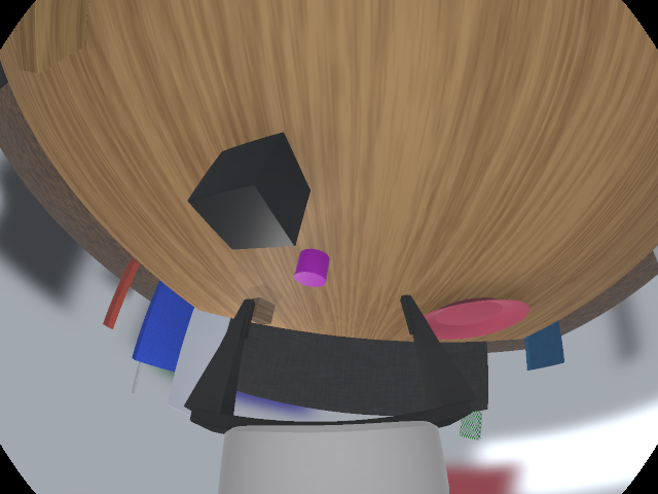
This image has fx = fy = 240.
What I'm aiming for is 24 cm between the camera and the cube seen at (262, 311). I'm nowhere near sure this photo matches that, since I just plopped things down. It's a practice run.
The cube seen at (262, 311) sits 34 cm from the camera.
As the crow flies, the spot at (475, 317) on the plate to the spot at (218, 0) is 42 cm.
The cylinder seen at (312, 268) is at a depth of 20 cm.
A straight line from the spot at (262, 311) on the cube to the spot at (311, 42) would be 34 cm long.
